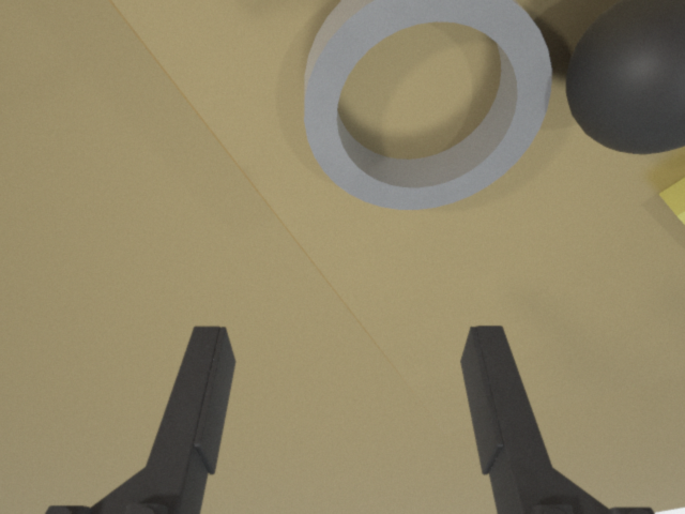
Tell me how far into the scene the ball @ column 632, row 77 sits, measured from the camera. 169 millimetres
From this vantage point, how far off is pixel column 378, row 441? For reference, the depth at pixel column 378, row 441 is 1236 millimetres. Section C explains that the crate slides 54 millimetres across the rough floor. 1236 millimetres
